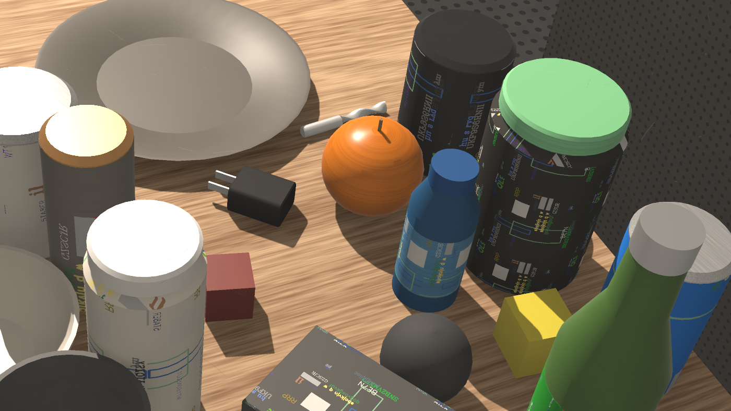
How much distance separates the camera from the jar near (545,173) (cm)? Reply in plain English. Looks like 69.1 cm.
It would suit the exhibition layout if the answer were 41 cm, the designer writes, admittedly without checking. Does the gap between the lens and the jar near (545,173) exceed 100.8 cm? no
